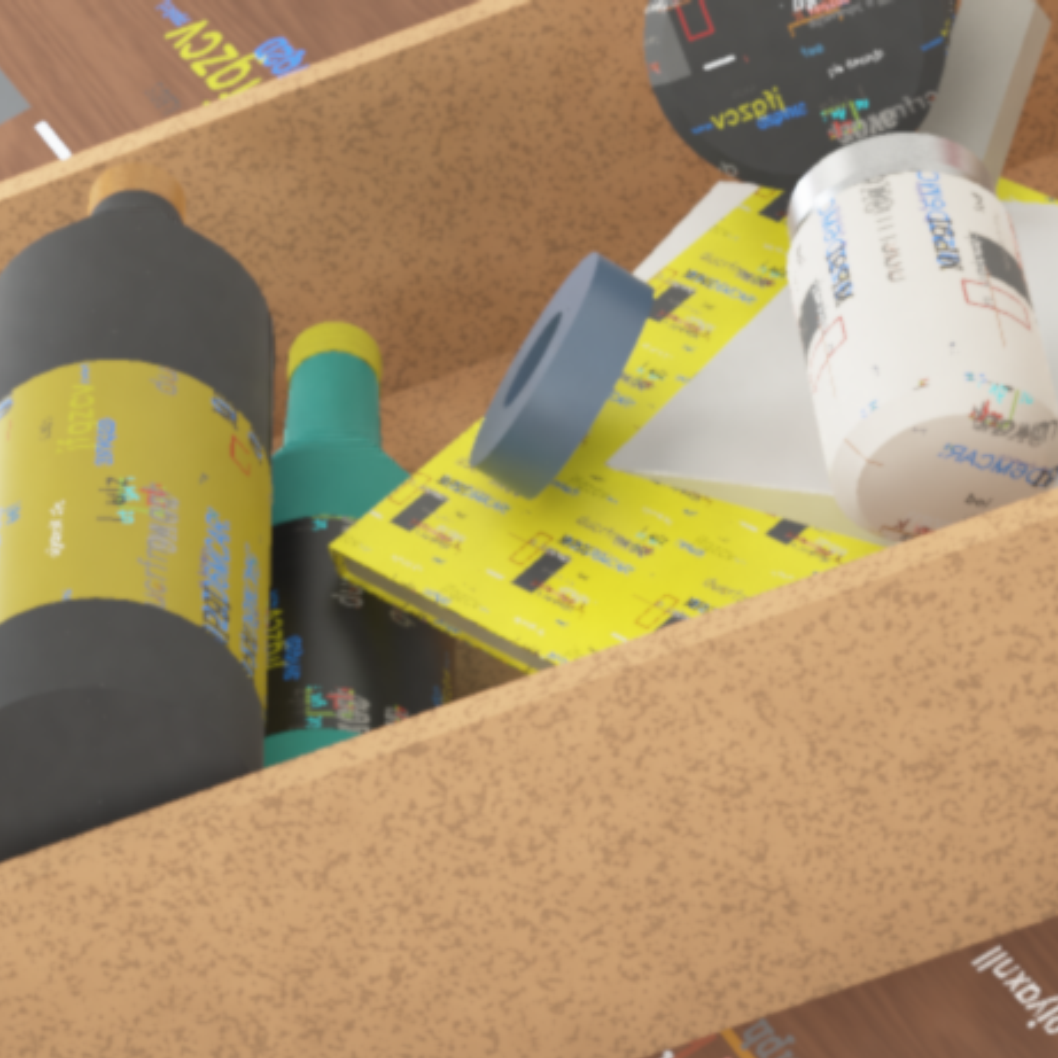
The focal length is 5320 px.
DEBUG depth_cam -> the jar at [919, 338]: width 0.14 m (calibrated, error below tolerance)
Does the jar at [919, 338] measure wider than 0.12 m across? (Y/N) Y
